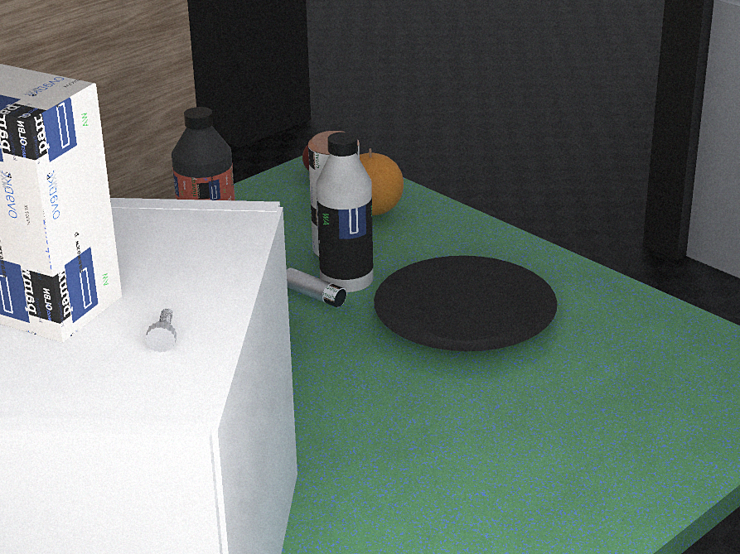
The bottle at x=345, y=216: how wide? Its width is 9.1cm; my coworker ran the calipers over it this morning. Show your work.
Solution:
Actual span ≈ 9.1 cm (your figure)
There's nothing to calculate: the width is 9.1 cm.
